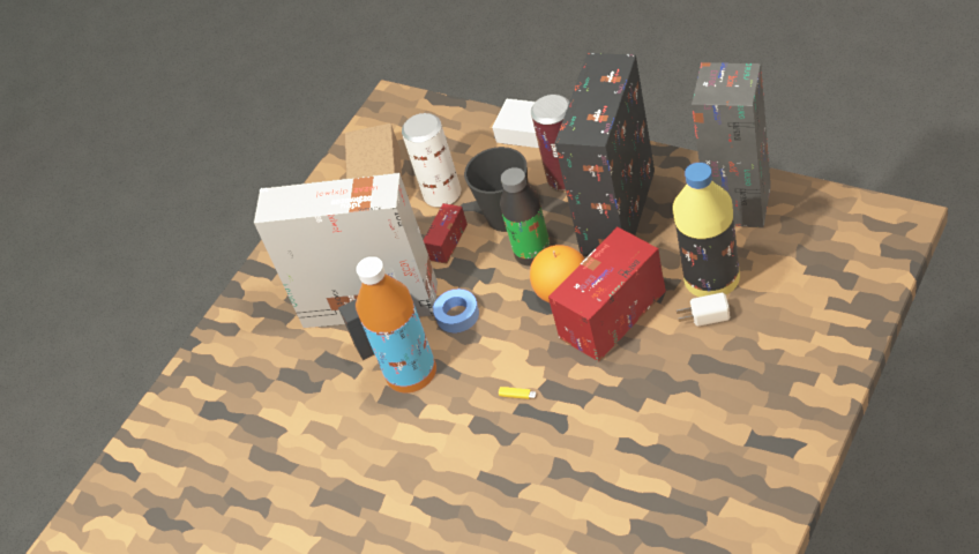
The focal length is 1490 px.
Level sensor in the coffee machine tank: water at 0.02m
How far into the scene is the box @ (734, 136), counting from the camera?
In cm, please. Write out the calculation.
Physical size ≈ 8.6 cm
Opposite edges: (697, 147), (766, 142)
Apparent size = sqrt((766 - 697)^2 + (147 - 142)^2) = 69 px
Distance from the camera = focal length * physical size / apparent size = 1490 * 8.6 / 69 = 185.7 cm
